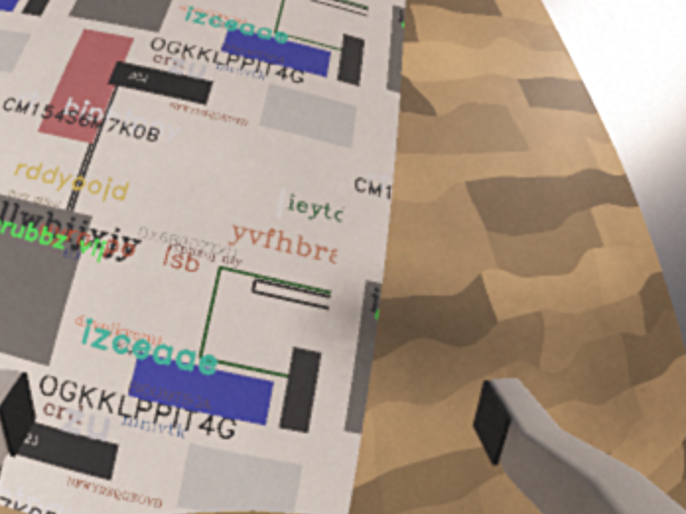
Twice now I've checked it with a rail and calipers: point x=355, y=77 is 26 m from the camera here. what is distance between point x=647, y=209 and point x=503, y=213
About 10.5 centimetres.
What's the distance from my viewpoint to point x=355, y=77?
About 26 centimetres, going by the photo. Is 26 m a typo?
